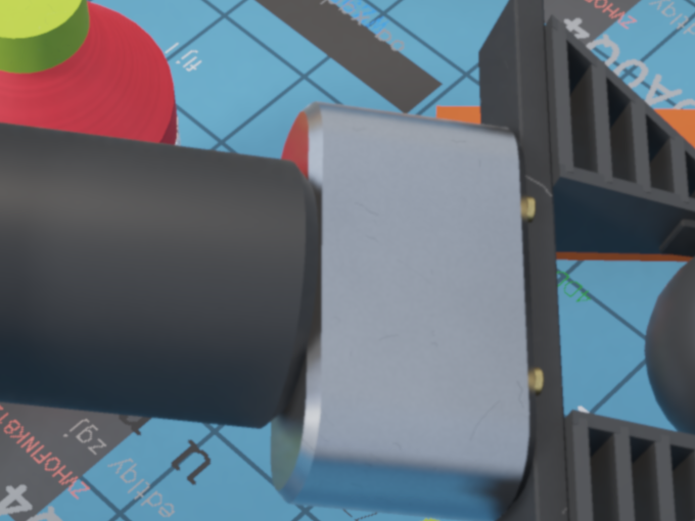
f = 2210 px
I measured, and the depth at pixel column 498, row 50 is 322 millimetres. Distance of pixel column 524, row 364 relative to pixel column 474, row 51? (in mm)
240
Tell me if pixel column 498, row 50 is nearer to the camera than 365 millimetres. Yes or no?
yes
